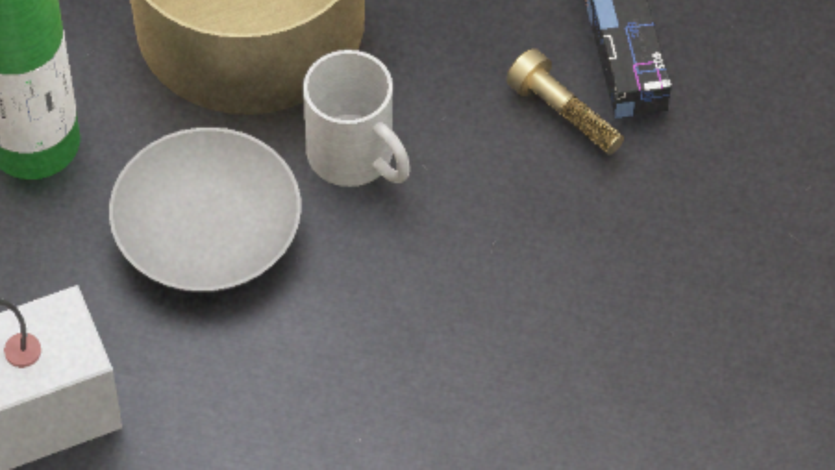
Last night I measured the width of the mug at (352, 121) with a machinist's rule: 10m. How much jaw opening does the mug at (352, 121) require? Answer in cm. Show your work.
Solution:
10m can't be right, so I'll go by the picture.
Distance from the camera: about 226.6 cm
Endpoints: (306, 121), (390, 114)
Size in the image = sqrt((390 - 306)^2 + (121 - 114)^2) = 84 px
Focal length: about 2860 px
Actual size = distance from the camera * size in the image / focal length = 226.6 * 84 / 2860 = 6.7 cm
